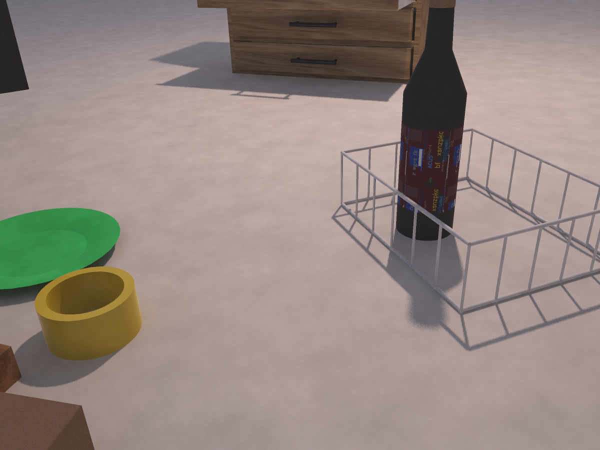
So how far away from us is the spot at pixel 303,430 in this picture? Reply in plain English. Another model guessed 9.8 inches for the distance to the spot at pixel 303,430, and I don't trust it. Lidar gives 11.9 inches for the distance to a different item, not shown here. In camera coordinates, the spot at pixel 303,430 has a depth of 18 inches.
